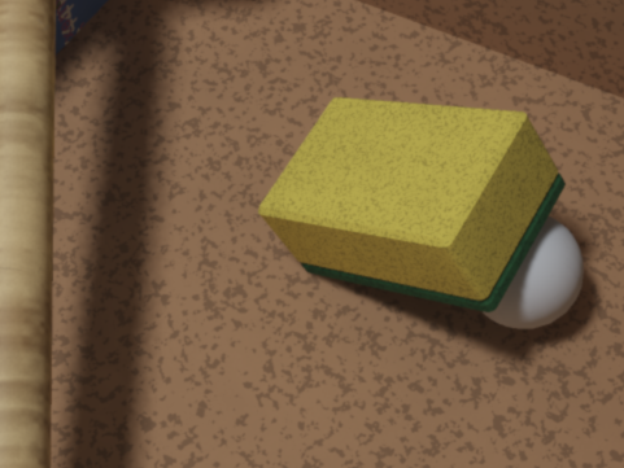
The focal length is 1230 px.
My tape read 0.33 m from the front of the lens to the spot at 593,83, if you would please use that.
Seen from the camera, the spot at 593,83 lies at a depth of 0.33 m.
